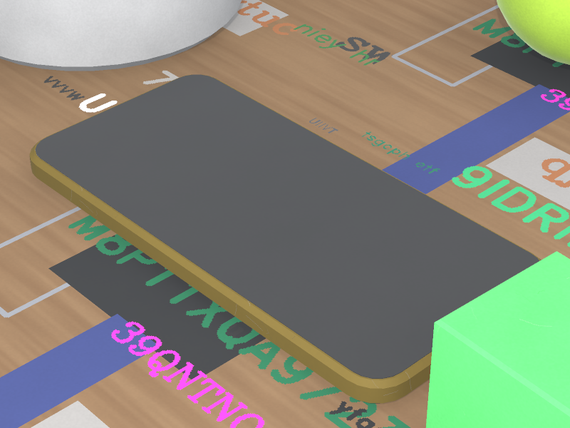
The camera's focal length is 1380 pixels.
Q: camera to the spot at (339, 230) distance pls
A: 39.9 centimeters.
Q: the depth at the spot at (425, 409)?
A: 35 centimeters.
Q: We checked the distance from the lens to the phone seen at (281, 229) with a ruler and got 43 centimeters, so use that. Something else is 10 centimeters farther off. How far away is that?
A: 53 centimeters.
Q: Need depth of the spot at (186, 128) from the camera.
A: 47.9 centimeters.
